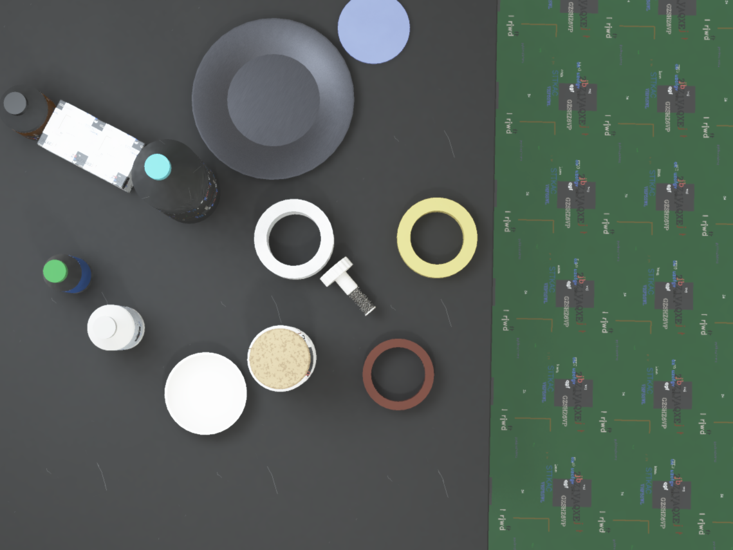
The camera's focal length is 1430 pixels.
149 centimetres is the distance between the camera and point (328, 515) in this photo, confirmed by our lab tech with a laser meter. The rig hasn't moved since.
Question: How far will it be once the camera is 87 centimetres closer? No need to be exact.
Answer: Going by the figure you gave, it's 62 centimetres.

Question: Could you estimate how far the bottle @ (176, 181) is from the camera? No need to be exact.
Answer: Depth: 130 centimetres.

